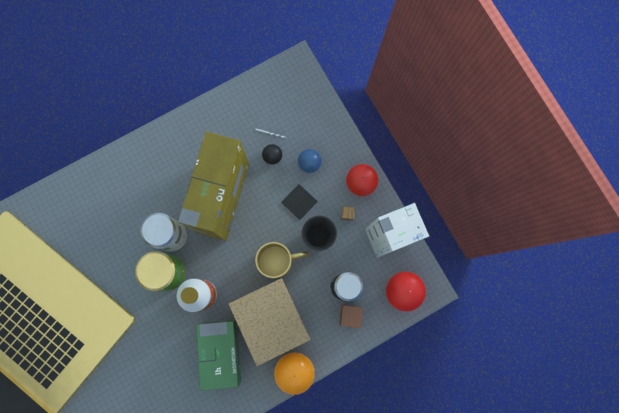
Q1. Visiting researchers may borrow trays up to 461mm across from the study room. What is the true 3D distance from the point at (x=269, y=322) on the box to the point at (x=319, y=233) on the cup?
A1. 219mm

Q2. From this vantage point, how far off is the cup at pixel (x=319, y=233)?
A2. 1200mm

